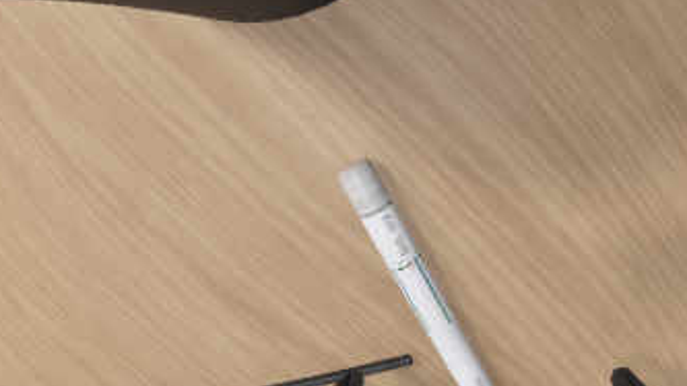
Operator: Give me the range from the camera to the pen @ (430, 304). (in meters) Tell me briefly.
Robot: In camera coordinates, the pen @ (430, 304) has a depth of 0.12 m.
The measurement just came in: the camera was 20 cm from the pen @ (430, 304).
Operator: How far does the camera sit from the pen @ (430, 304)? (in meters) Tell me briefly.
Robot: The camera is separated from the pen @ (430, 304) by 0.2 m.
